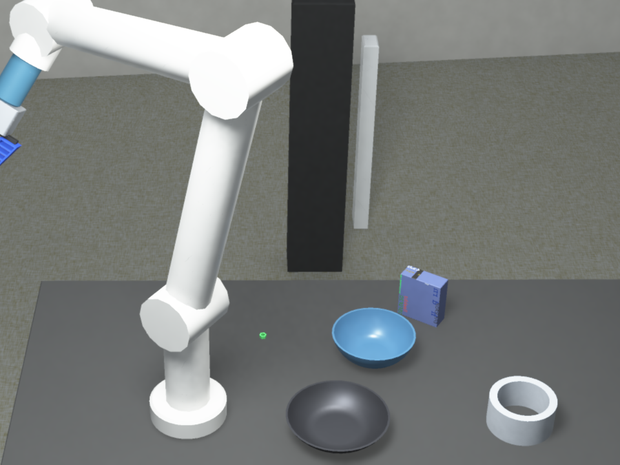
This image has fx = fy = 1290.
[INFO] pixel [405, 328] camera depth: 6.7 ft
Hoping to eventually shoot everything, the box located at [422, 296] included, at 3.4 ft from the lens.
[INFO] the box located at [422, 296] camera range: 6.8 ft
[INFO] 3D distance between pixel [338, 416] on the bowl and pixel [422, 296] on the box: 0.9 ft
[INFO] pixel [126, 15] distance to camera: 5.7 ft
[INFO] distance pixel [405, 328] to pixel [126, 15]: 2.2 ft
